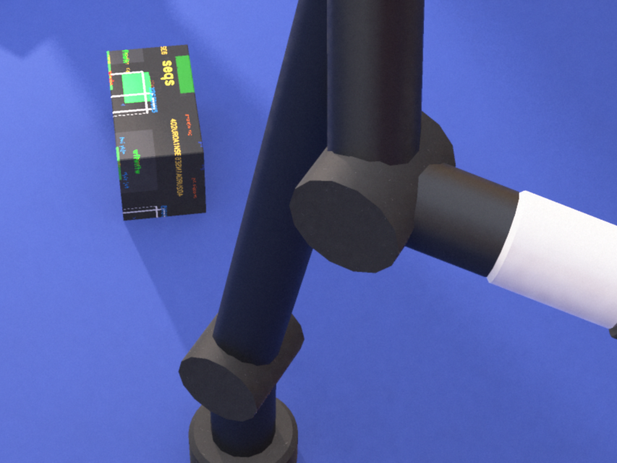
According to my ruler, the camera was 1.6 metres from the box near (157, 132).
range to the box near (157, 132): 1.6 metres
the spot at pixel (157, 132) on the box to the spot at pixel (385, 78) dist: 0.705 metres
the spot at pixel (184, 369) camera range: 1.309 metres
